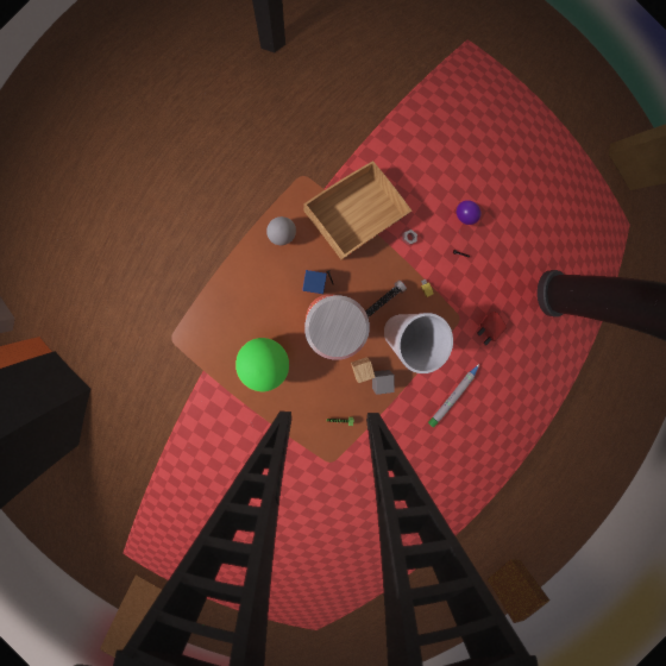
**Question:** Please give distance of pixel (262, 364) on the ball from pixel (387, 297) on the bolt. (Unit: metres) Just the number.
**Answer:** 0.193

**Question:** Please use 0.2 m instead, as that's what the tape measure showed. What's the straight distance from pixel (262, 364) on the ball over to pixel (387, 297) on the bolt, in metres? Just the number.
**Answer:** 0.2

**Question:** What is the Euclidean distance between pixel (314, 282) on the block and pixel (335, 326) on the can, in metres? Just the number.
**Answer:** 0.111

